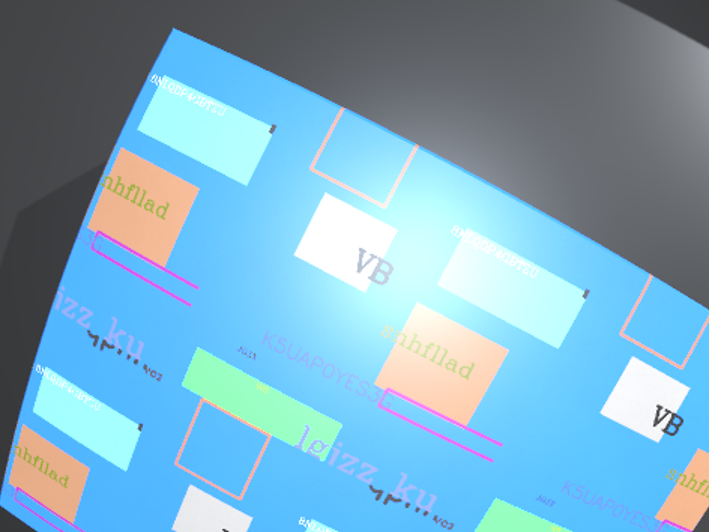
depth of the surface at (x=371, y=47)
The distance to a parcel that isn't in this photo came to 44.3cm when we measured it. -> 24.5cm
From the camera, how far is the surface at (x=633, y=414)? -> 15.8cm
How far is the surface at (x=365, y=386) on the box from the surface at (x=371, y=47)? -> 14.7cm
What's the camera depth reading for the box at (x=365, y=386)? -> 16.6cm
